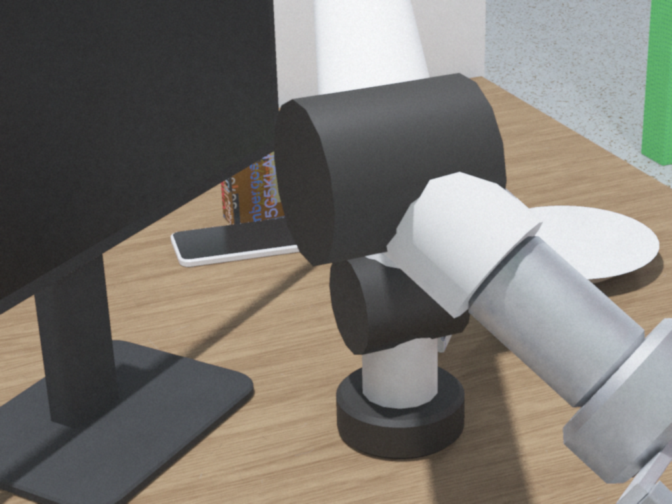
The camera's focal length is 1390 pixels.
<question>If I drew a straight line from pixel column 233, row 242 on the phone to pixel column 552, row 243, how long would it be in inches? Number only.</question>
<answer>12.8</answer>
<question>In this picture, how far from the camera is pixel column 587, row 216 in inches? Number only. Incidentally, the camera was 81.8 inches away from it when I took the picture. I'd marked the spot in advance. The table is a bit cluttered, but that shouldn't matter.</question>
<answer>81.8</answer>
